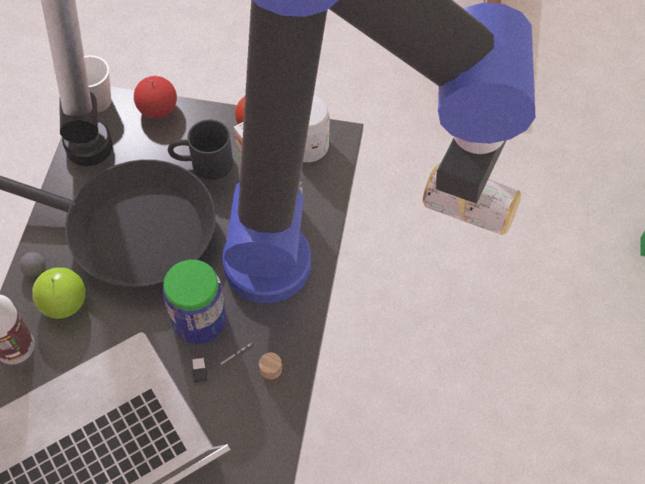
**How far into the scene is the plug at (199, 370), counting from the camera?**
about 139 centimetres

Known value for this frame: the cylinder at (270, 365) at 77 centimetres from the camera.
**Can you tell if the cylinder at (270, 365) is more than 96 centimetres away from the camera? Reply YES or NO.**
NO

